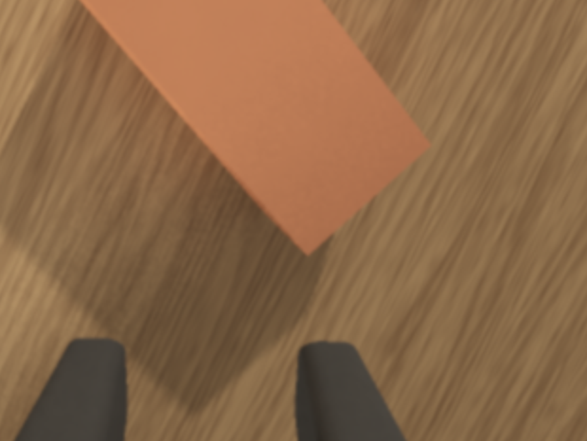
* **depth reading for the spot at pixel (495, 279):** 282 millimetres
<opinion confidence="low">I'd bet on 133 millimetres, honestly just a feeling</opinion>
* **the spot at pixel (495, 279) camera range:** 282 millimetres
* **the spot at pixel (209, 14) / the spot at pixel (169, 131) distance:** 52 millimetres
